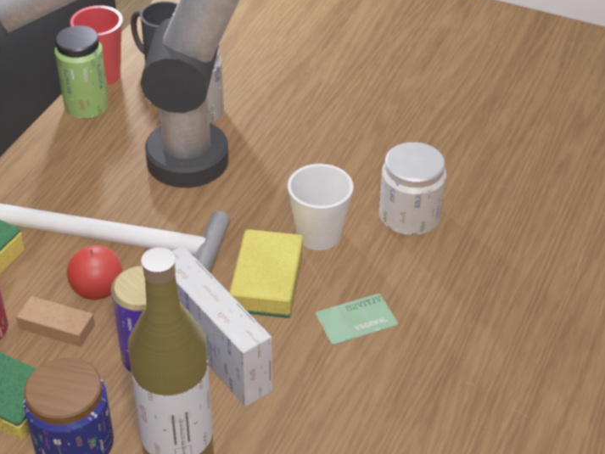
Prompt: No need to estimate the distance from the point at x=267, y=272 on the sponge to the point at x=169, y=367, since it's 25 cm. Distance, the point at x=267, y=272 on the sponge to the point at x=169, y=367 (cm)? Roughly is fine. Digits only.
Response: 25

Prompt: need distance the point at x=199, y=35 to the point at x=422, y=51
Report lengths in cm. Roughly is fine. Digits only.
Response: 37

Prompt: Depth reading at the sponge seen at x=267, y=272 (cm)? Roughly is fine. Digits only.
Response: 109

